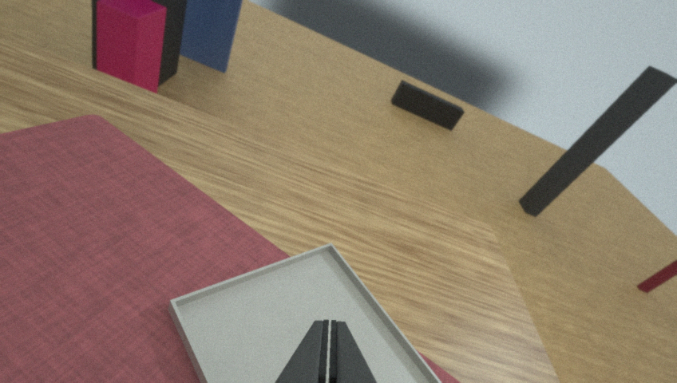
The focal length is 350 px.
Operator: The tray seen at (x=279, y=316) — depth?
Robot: 26.5 centimetres
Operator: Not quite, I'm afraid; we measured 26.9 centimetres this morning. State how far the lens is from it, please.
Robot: 26.9 centimetres
